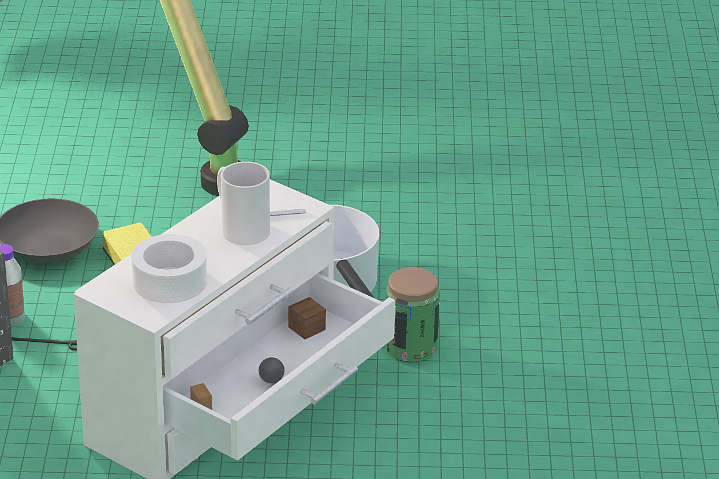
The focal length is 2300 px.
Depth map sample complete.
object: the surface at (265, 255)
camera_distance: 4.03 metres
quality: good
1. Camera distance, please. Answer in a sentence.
The depth is 4.03 metres.
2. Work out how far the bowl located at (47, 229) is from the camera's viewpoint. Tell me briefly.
4.66 metres from the camera.
